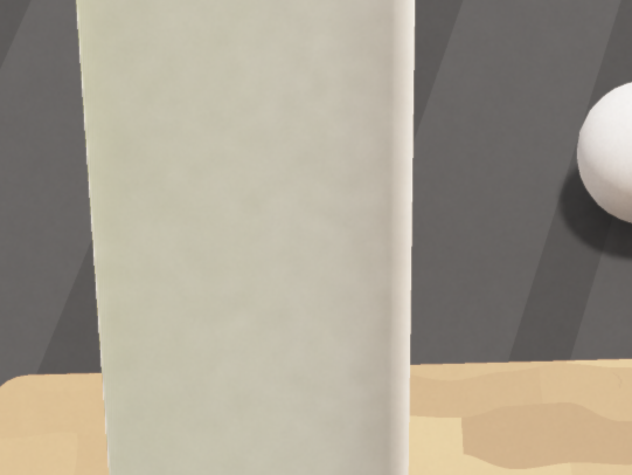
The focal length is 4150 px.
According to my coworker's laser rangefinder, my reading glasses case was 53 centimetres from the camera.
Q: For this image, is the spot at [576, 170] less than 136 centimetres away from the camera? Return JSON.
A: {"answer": true}
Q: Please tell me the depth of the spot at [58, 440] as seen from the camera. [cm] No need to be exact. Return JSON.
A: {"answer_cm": 99}
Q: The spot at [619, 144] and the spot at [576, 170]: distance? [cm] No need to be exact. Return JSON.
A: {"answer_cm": 4}
